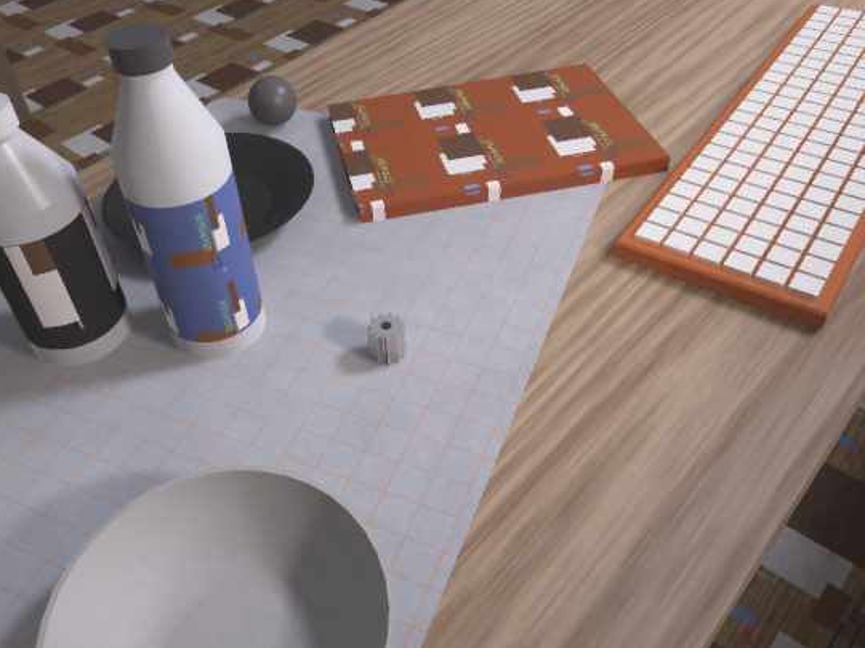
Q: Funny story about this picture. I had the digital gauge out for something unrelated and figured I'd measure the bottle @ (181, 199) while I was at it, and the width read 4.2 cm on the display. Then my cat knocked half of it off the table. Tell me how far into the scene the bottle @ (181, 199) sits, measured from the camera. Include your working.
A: Physical size ≈ 4.2 cm (your figure)
Edges: (128, 208), (233, 172)
Apparent size = √((233 - 128)² + (208 - 172)²) = 111 px
Focal length ≈ 760 px
Depth = focal length · physical size / apparent size = 760 · 4.2 / 111 = 28.8 cm
